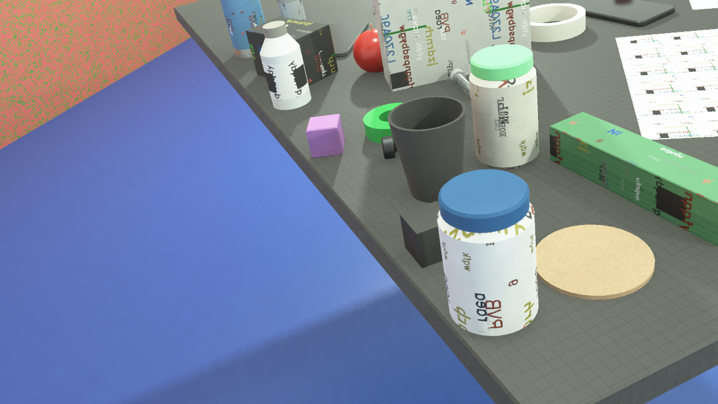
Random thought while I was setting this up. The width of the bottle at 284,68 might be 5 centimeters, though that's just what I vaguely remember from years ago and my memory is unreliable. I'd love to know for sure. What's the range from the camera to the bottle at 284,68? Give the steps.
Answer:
Real span ≈ 5.3 cm
Endpoints: (263, 70), (302, 60)
Apparent span = √((302 - 263)² + (70 - 60)²) = 40 px
Focal length ≈ 690 px
Depth = focal length · real span / apparent span = 690 · 5.3 / 40 = 91.4 cm
